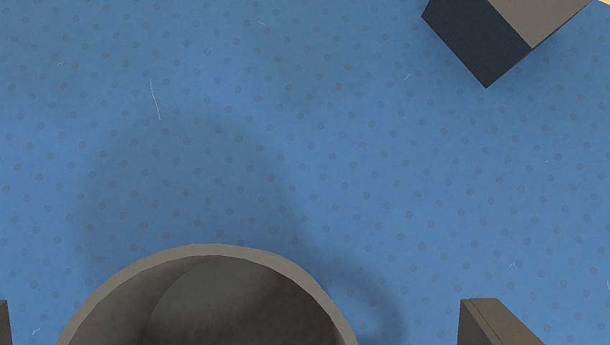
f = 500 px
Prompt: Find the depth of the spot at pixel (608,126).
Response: 221mm.

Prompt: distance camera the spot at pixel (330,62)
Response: 223mm.

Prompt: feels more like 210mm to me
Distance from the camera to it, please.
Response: 223mm.

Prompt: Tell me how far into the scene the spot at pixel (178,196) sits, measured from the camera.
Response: 212mm.

